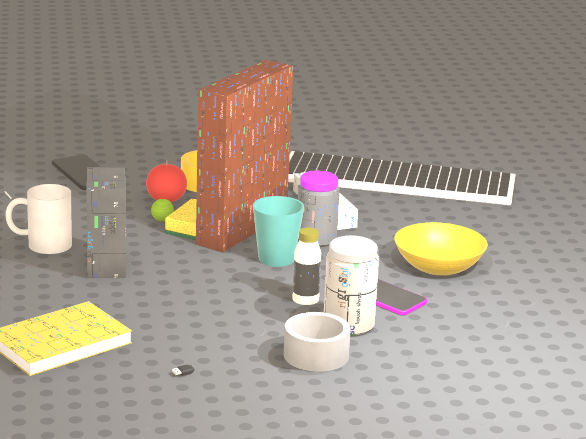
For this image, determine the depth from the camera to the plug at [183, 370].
Approximately 2.31 m

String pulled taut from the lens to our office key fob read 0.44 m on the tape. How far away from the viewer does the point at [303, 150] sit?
Approximately 3.15 m

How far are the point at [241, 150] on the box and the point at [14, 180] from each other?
Approximately 0.51 m

